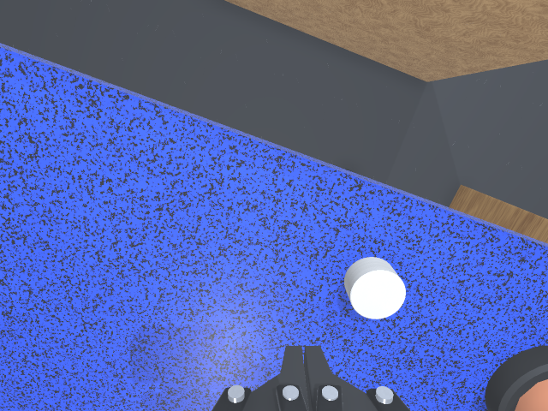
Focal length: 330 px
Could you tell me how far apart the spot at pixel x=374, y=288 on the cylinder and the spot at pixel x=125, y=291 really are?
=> around 18.6 centimeters
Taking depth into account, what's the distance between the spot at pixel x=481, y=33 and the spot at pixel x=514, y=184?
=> around 71.8 centimeters
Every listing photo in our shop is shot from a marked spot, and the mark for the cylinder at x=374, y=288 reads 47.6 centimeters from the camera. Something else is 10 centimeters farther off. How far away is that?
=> 57.6 centimeters
